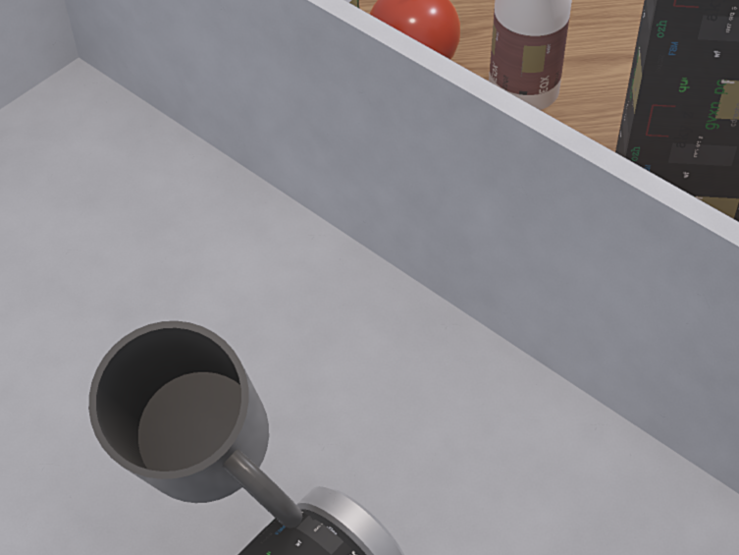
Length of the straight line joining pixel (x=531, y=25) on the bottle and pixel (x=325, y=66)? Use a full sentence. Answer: The segment joining pixel (x=531, y=25) on the bottle and pixel (x=325, y=66) has a length of 6.6 inches.
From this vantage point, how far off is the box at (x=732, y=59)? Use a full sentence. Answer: The distance between the lens and the box at (x=732, y=59) is 26.3 inches.
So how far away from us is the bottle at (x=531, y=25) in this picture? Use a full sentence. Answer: Along the camera's viewing axis, the bottle at (x=531, y=25) is 30.5 inches out.
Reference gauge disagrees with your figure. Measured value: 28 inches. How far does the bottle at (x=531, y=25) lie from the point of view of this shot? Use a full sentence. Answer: The bottle at (x=531, y=25) has a depth from the camera of 28 inches.
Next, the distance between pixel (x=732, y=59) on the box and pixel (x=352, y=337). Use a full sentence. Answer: The straight-line distance between pixel (x=732, y=59) on the box and pixel (x=352, y=337) is 9.3 inches.
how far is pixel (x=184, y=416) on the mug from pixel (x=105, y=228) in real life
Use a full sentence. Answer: In the real scene, pixel (x=184, y=416) on the mug and pixel (x=105, y=228) are separated by 7 inches, point to point.
